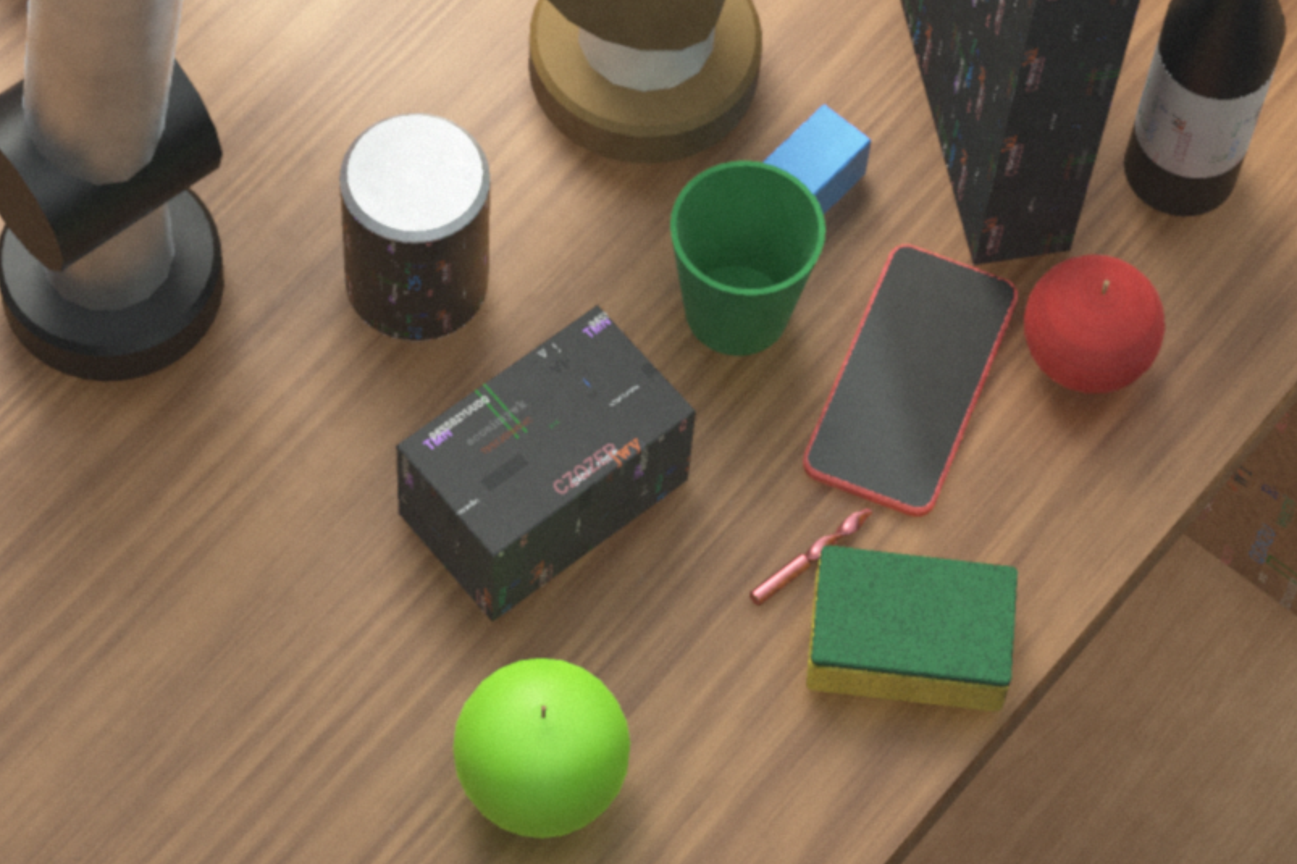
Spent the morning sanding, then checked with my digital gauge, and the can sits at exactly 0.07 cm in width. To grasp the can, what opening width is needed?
It looks closer to 0.07 meters, so I'd double-check that 0.07 cm.
